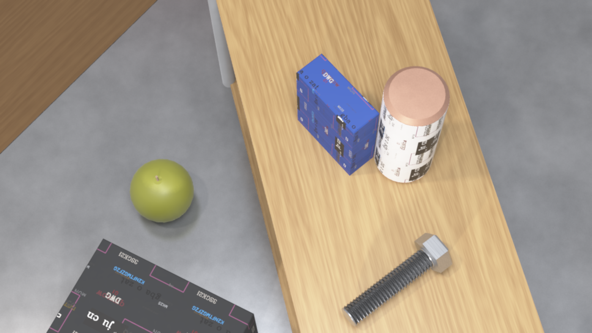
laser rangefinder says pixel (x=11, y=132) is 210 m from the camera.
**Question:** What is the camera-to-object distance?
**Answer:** It looks closer to 208.8 cm, so I'd double-check that 210 m.

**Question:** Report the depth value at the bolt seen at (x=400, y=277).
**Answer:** Approximately 86 cm.

